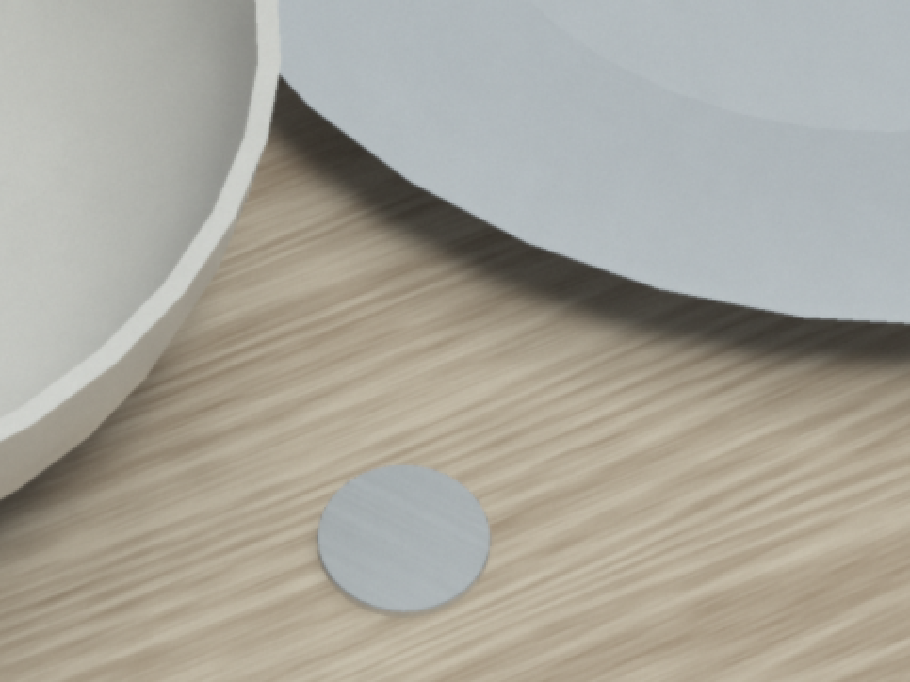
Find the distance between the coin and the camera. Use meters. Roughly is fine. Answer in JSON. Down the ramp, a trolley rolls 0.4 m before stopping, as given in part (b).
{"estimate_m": 0.41}
